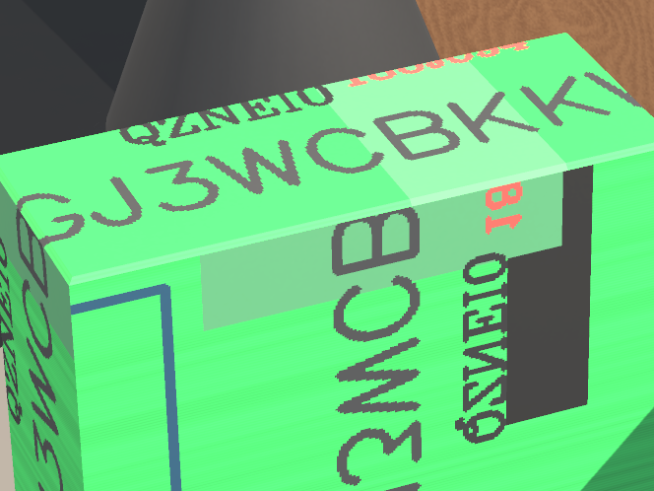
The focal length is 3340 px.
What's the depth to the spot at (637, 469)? About 50.2 centimetres from the camera.
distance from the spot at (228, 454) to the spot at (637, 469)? approx 6.9 centimetres
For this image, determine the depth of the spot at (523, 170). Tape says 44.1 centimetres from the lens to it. 44.1 centimetres from the camera.
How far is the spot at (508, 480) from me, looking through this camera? The camera is 46.5 centimetres from the spot at (508, 480).
